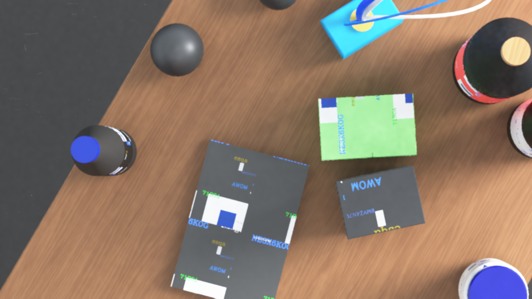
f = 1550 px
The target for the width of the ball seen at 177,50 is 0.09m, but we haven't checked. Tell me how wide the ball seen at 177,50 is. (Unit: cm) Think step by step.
Distance from the camera ≈ 191.1 cm
Edge pixels: (158, 68), (195, 31)
Apparent size = sqrt((195 - 158)^2 + (68 - 31)^2) = 52 px
Real size = distance from the camera * apparent size / focal length = 191.1 * 52 / 1550 = 6.4 cm
